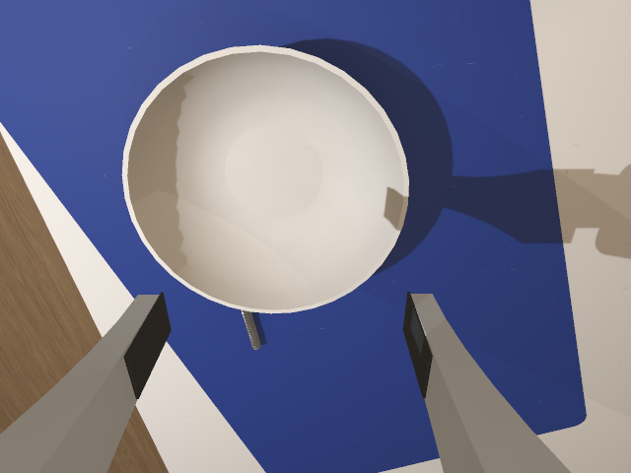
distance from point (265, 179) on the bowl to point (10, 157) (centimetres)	94.7
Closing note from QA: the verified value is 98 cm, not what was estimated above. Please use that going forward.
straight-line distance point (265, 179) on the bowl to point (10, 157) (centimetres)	98
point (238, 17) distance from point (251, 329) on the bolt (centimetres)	23.9
